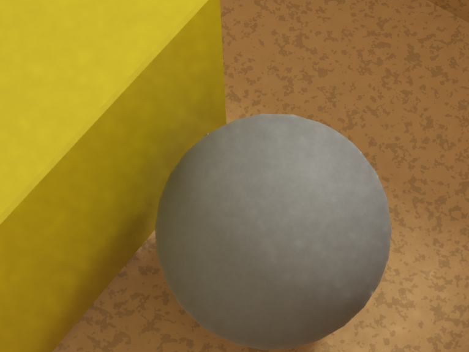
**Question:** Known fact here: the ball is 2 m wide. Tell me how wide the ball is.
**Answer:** Roughly 2 inches. The 2 m figure must have the wrong number or unit.

